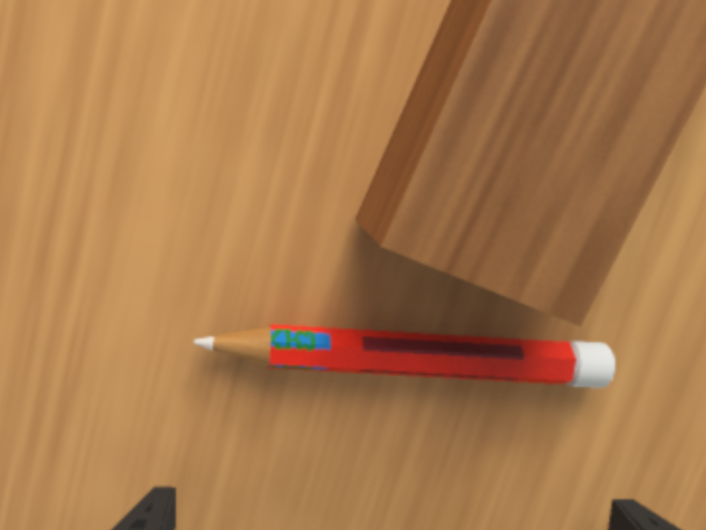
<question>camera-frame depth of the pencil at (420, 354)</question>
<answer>approx. 17.2 cm</answer>
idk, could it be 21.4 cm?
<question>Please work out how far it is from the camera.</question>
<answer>approx. 17.2 cm</answer>
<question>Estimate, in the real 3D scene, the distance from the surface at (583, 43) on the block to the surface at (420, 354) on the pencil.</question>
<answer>approx. 7.1 cm</answer>
